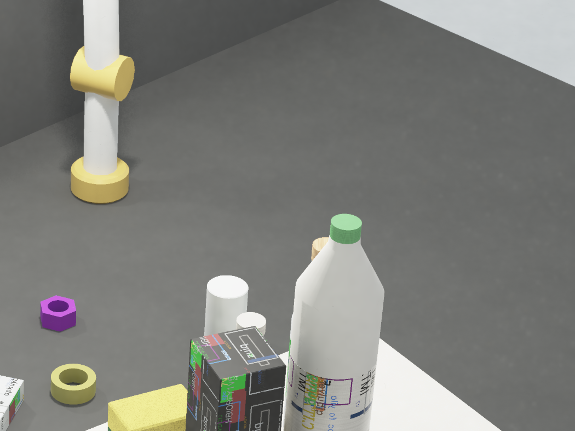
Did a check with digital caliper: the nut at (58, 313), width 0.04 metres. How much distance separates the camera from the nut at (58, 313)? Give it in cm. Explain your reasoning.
Real size = 4.0 cm (as stated)
Endpoints: (40, 313), (75, 313)
Apparent size = 75 − 40 = 35 px
Focal length ≈ 2130 px
Depth = focal length × real size / apparent size = 2130 × 4.0 / 35 = 243.4 cm
